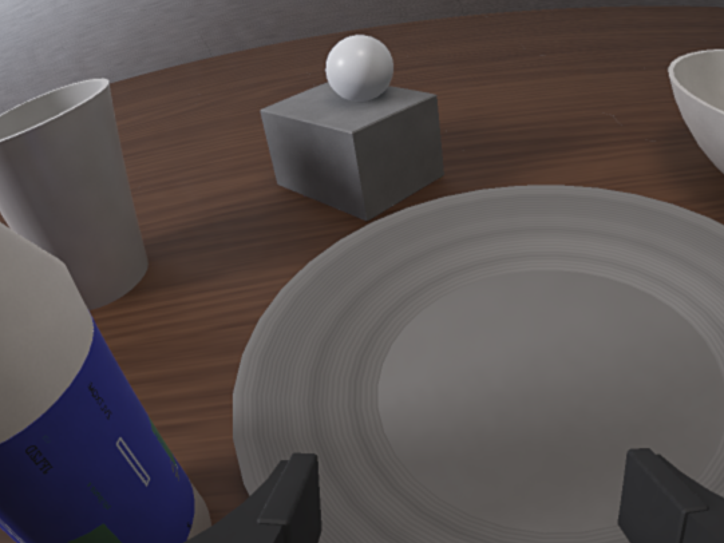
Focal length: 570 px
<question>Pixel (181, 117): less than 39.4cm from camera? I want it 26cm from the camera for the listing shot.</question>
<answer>no</answer>
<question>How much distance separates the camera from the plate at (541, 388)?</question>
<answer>20cm</answer>
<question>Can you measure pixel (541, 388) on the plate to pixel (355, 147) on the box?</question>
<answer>16.2cm</answer>
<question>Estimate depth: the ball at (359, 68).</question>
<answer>30.5cm</answer>
